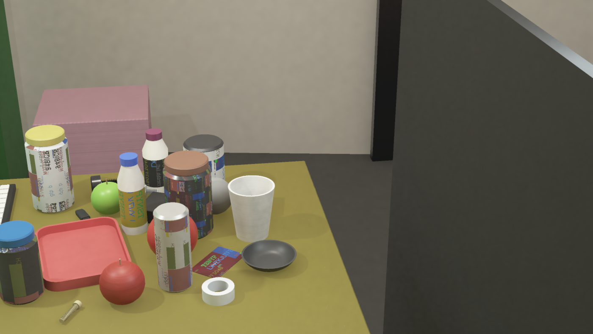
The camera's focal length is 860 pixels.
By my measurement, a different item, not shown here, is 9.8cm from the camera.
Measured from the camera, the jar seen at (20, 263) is 126.2cm away.
